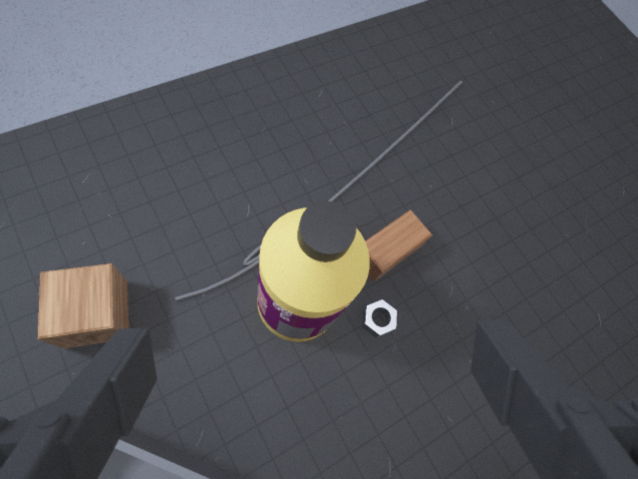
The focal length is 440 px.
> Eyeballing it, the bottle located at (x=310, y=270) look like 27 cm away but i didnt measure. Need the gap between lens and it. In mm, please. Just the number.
240
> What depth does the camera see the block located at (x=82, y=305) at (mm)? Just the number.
297
